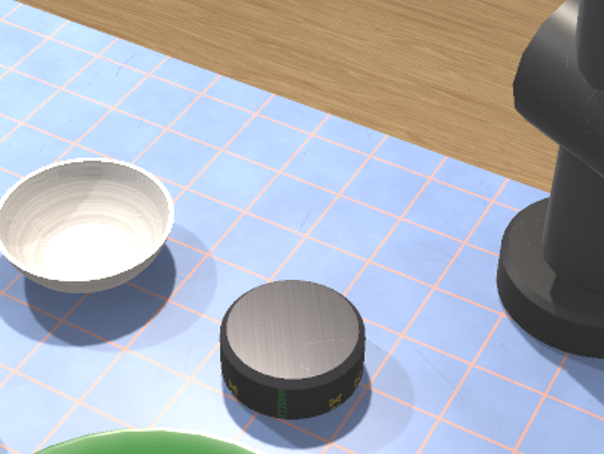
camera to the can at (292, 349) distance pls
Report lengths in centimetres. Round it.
78 centimeters
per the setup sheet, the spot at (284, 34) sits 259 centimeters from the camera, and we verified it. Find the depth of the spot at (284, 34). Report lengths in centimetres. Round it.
259 centimeters
